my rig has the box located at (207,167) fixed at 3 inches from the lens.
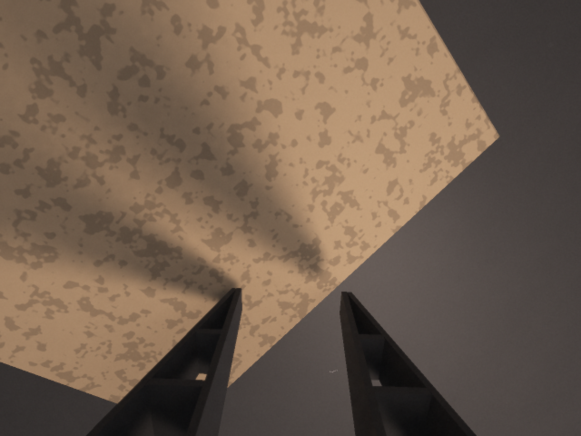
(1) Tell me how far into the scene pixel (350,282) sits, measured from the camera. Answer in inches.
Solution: Roughly 5.5 inches.
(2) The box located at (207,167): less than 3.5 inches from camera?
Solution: Yes.
